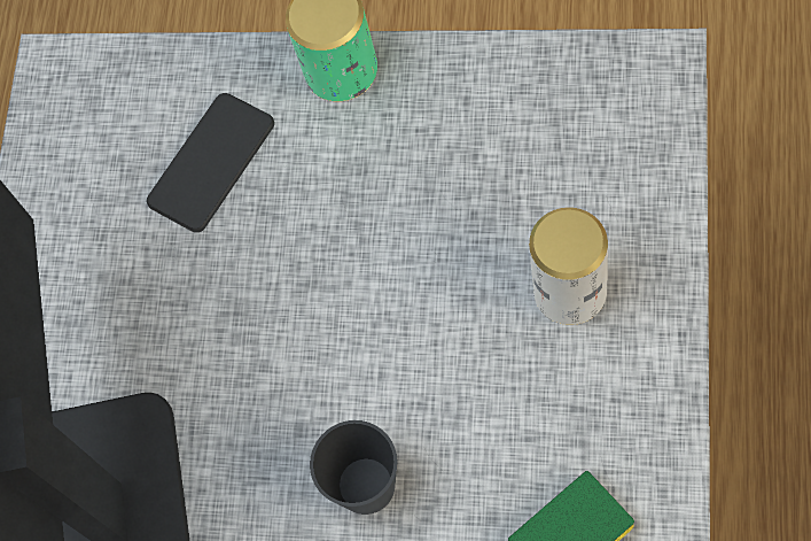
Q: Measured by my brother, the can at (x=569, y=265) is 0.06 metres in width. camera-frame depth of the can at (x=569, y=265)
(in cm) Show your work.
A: Physical size = 6.0 cm (as stated)
Edge pixels: (531, 266), (607, 266)
Size in the image = 607 − 531 = 76 px
Focal length ≈ 1540 px
Depth = focal length × physical size ÷ size in the image = 1540 × 6.0 ÷ 76 = 121.6 cm
